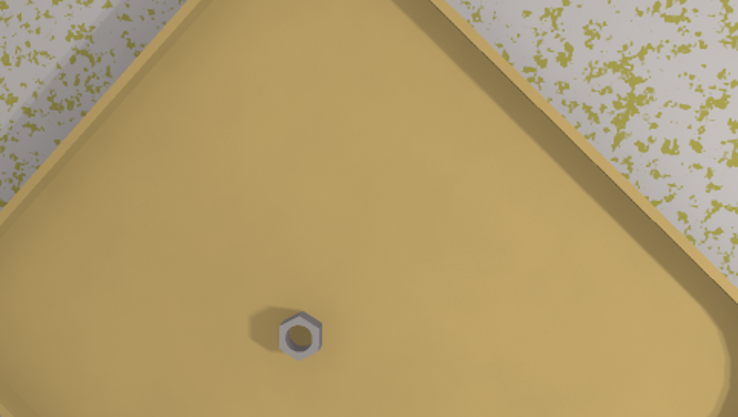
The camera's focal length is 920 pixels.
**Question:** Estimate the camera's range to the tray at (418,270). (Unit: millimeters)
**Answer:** 364 millimeters.

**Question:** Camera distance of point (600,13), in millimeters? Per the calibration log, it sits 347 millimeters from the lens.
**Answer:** 347 millimeters.

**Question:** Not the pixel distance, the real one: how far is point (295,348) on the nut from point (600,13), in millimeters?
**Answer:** 174 millimeters.

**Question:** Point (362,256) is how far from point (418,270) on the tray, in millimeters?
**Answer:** 22 millimeters.

